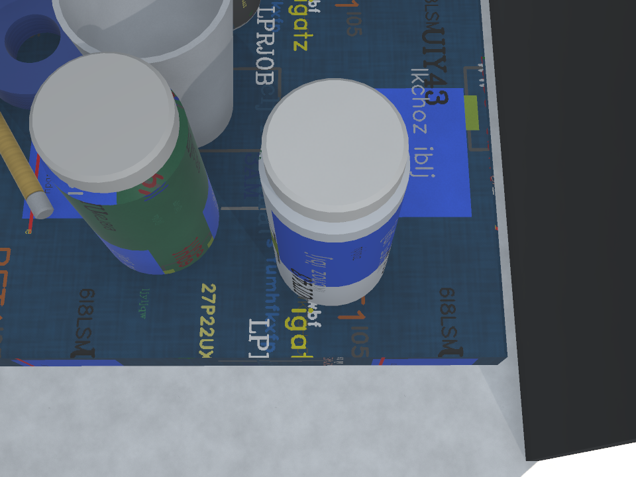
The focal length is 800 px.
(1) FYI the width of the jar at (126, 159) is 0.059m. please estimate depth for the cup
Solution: The camera is separated from the cup by 0.439m.
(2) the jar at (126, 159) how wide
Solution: In reality, the jar at (126, 159) is 0.059m wide.
